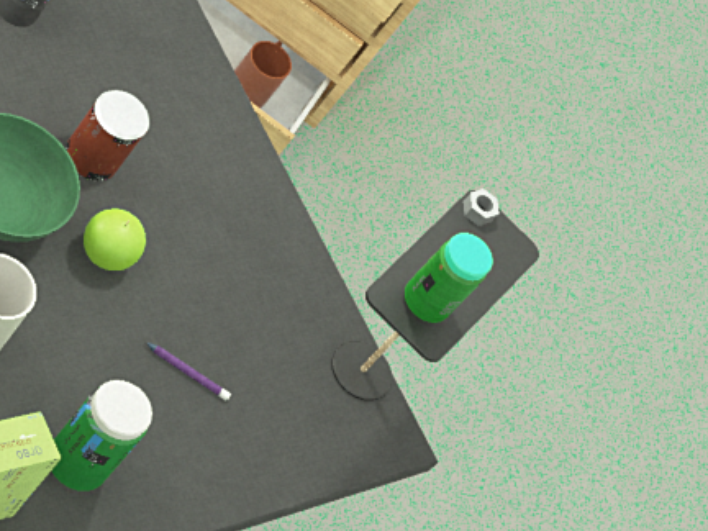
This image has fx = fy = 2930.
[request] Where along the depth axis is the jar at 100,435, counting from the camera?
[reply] 11.3 ft
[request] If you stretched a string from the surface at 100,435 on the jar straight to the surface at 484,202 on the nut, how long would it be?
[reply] 2 ft
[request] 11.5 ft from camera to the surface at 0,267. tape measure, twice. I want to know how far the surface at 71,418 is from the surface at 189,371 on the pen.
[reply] 0.8 ft
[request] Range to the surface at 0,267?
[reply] 11.5 ft
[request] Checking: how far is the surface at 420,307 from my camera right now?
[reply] 11.5 ft
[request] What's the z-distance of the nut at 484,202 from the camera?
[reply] 12 ft
